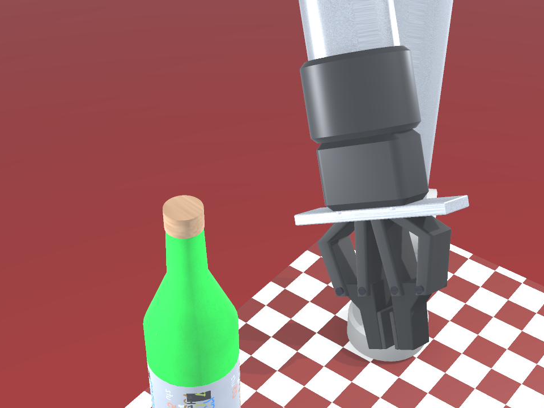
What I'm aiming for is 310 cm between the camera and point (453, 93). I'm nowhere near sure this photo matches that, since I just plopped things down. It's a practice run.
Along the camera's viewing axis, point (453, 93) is 299.1 cm out.
